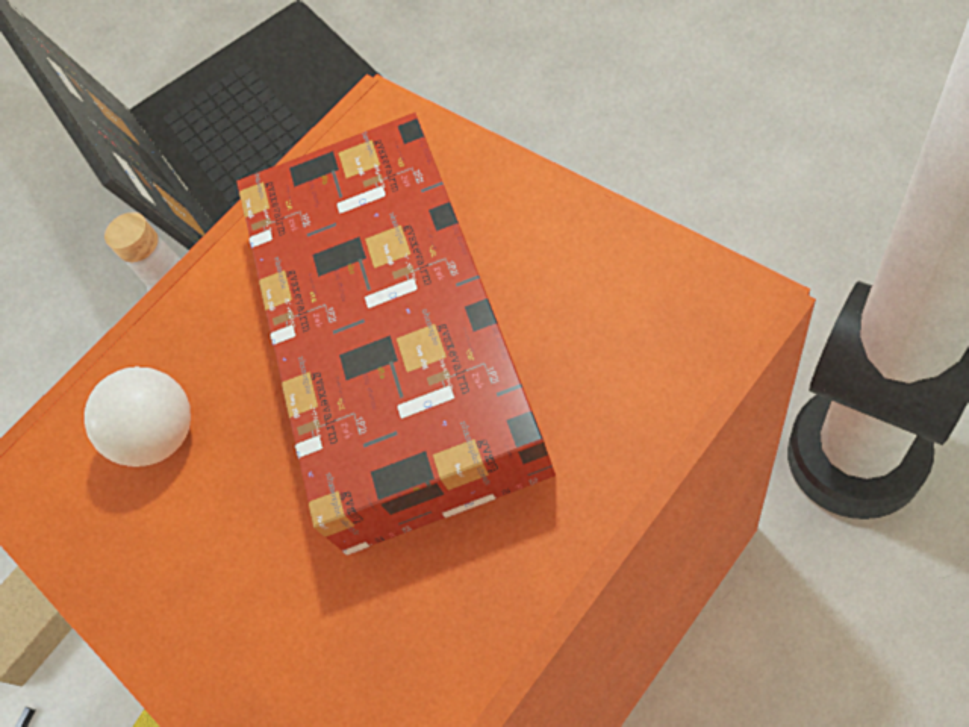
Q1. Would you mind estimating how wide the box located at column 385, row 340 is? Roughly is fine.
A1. 9cm

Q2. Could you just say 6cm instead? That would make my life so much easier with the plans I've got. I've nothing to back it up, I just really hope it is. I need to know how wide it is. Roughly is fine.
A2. 9cm

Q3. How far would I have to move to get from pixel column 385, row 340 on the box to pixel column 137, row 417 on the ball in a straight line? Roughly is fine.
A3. 11cm

